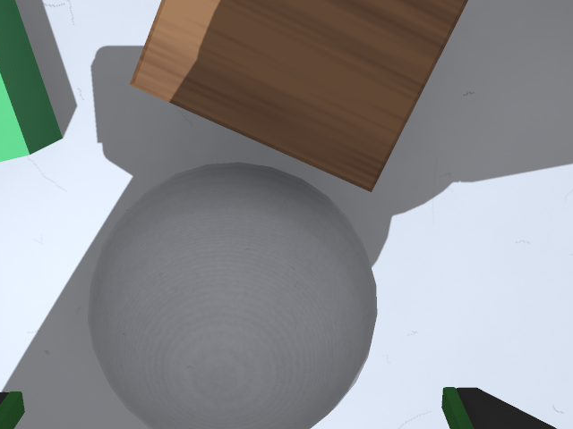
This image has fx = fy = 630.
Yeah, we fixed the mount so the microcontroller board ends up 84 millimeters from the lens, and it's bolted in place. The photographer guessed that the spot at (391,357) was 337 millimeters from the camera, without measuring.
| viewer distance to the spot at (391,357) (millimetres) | 193 |
